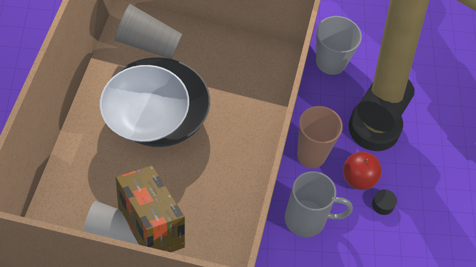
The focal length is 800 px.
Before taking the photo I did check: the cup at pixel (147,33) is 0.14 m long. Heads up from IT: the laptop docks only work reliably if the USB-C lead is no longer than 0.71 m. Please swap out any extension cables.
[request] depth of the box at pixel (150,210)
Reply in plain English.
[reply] The camera is separated from the box at pixel (150,210) by 1.61 m.
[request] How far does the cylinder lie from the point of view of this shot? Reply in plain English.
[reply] Relative to the camera, the cylinder sits at a depth of 1.89 m.
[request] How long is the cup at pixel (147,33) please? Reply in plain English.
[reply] The longest visible dimension of the cup at pixel (147,33) is 0.14 m.
